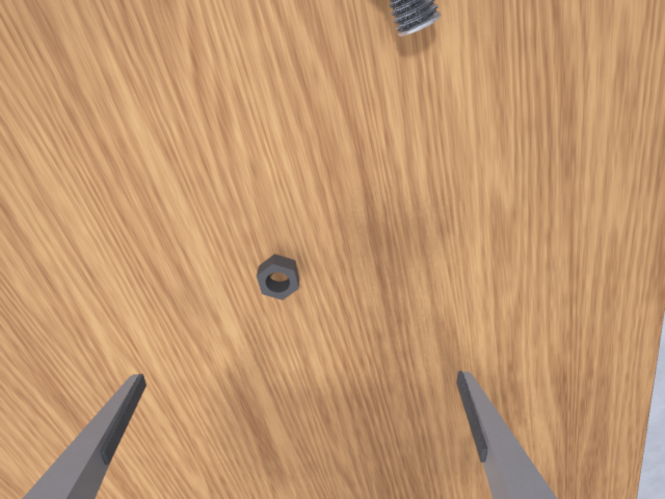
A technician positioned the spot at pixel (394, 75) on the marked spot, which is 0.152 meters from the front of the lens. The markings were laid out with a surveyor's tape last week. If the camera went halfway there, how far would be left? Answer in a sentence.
Going by the figure you gave, it's 0.076 meters.

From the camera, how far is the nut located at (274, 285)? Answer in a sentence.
The distance from the camera to the nut located at (274, 285) is 0.188 meters.

